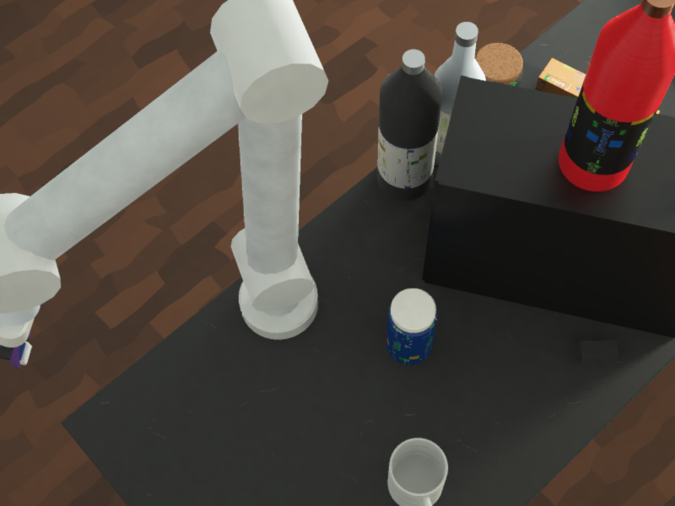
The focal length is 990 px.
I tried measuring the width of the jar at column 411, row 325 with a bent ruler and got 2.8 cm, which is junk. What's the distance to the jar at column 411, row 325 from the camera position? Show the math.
Actual size ≈ 6.3 cm
Edges: (388, 325), (435, 328)
Apparent size = √((435 - 388)² + (328 - 325)²) = 47 px
Depth = focal length × actual size / apparent size = 990 × 6.3 / 47 = 132.7 cm
